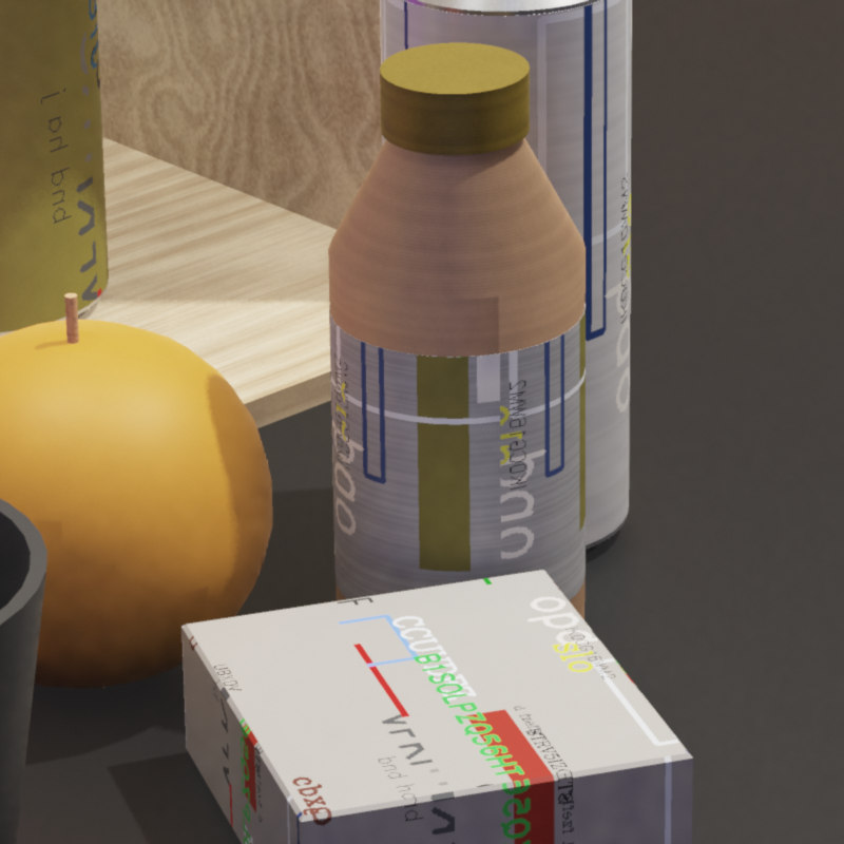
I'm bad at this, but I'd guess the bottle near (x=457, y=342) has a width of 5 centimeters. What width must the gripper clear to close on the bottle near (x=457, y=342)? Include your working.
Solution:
Distance: about 94.8 cm
Endpoints: (329, 331), (584, 331)
Size in pixels = 584 - 329 = 255 px
Focal length: about 4660 px
Real size = distance * size in pixels / focal length = 94.8 * 255 / 4660 = 5.2 cm
